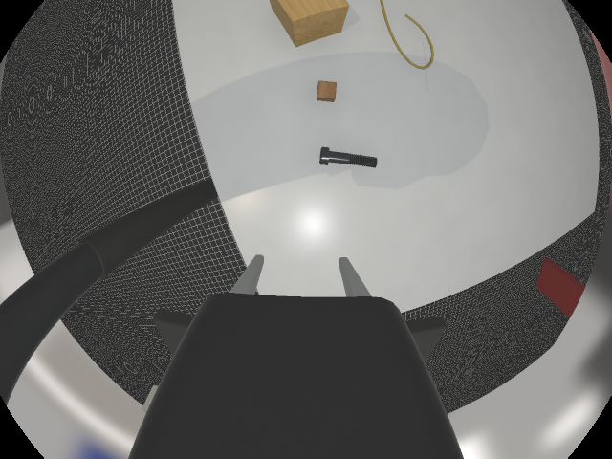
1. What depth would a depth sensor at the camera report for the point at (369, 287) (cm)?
About 28.1 cm.
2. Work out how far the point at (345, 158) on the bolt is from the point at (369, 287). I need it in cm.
About 17.5 cm.
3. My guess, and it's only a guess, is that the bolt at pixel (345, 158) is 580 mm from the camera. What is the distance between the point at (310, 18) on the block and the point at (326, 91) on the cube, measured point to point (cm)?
About 7.5 cm.
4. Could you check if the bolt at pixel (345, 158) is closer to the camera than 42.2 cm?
Yes.
